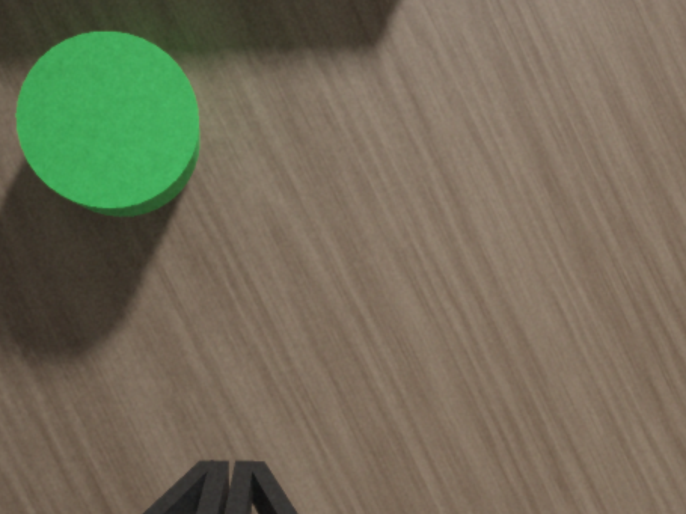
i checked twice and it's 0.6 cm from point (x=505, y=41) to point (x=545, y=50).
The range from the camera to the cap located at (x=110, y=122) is 8.5 cm.
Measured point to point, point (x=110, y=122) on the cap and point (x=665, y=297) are 8.1 cm apart.
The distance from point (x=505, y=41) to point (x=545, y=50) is 0.6 cm.
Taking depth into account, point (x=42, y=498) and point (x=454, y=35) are 8.3 cm apart.
